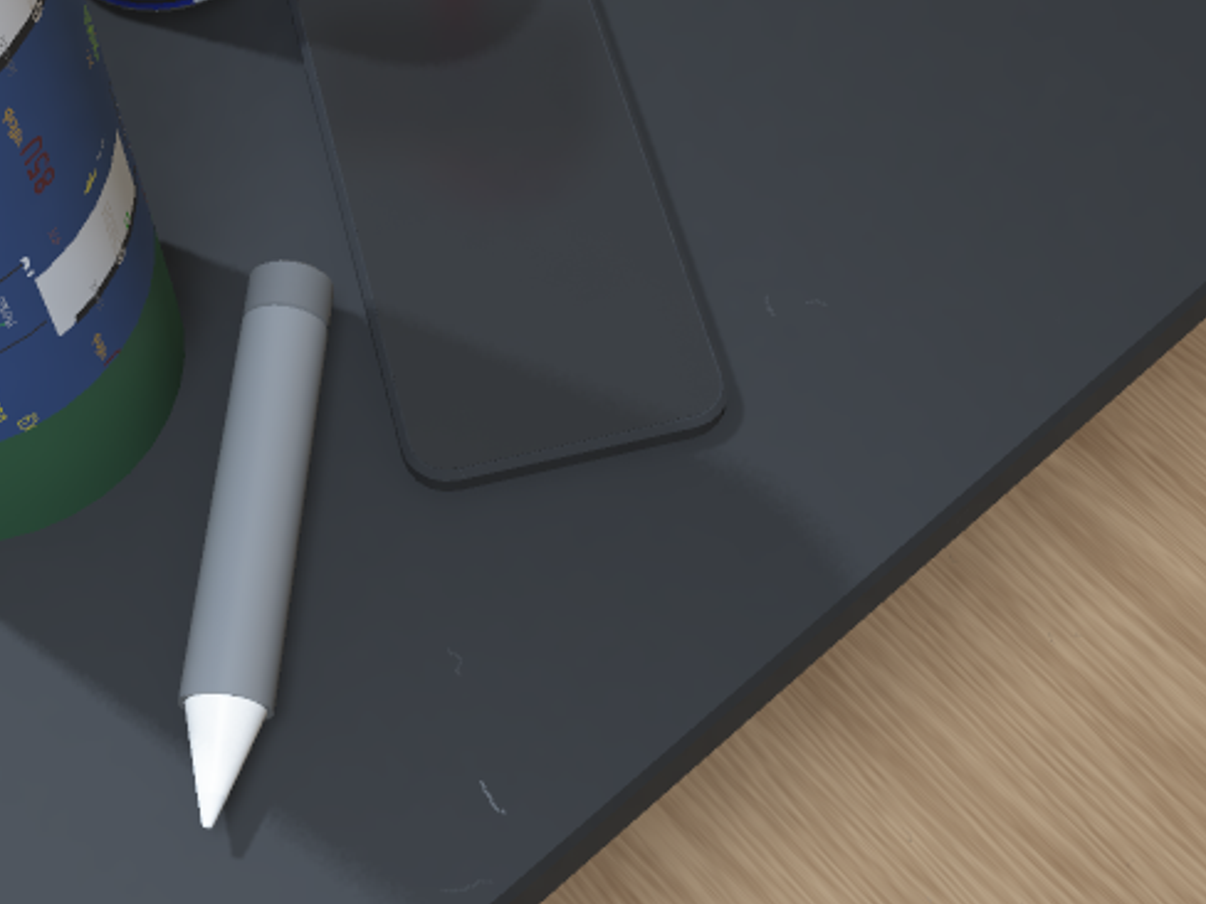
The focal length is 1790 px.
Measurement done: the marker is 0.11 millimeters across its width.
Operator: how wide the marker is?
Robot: Roughly 18 millimeters. The 0.11 millimeters figure must have the wrong number or unit.
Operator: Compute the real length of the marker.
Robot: 121 millimeters
